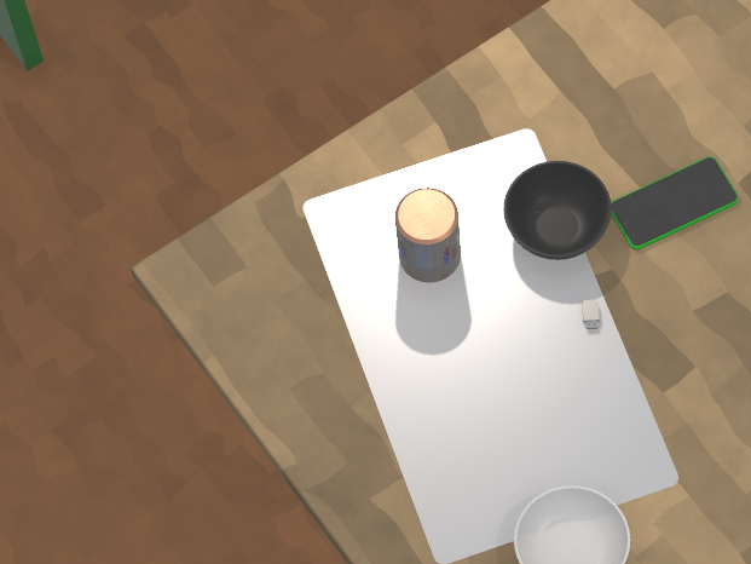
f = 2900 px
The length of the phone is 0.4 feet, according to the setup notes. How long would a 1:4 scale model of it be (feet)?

0.1

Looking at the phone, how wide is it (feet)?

0.2

